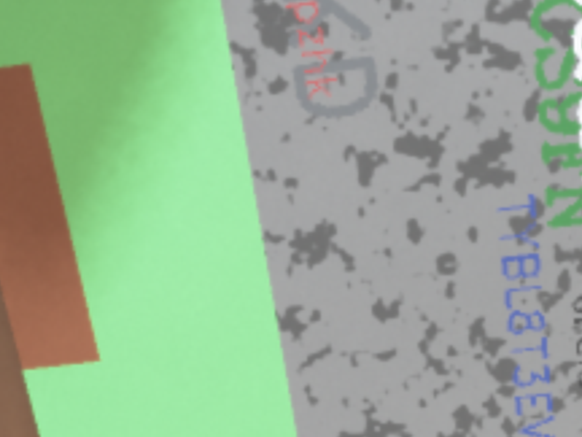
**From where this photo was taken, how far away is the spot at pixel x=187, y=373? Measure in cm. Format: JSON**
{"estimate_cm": 19.1}

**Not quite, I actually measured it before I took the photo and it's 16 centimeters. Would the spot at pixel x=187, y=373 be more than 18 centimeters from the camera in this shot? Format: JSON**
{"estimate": false}

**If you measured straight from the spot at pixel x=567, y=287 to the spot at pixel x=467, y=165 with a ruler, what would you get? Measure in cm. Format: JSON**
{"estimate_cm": 2.1}

